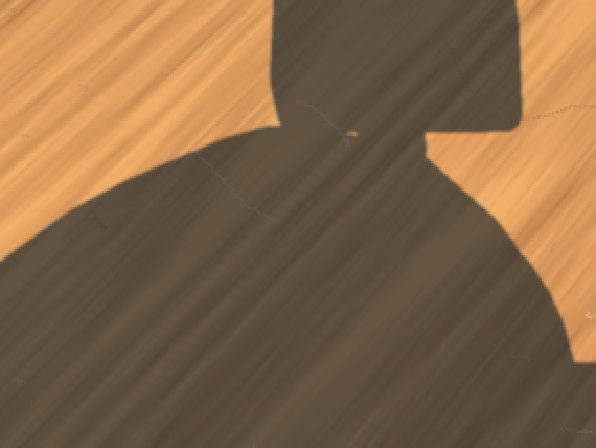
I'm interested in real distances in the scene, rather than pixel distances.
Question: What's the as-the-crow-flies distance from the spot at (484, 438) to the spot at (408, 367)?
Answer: 0.9 in

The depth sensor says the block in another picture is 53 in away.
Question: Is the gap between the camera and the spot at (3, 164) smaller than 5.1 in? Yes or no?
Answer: no

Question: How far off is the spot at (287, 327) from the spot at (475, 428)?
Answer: 1.9 in

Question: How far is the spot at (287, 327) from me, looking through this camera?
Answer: 6.1 in

